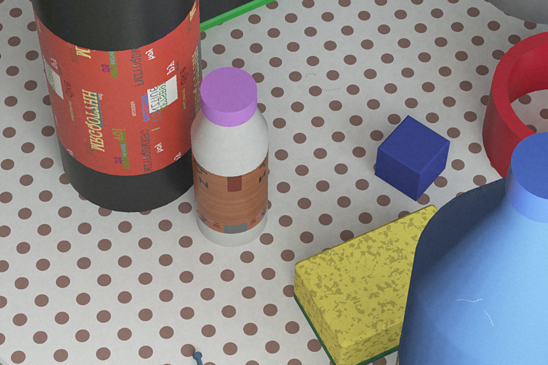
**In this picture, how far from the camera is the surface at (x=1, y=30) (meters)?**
Around 0.99 m.

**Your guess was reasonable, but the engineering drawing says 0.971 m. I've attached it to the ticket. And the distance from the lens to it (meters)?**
According to the information above, 0.971 m.

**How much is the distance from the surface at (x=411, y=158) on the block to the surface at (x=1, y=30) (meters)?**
0.278 m

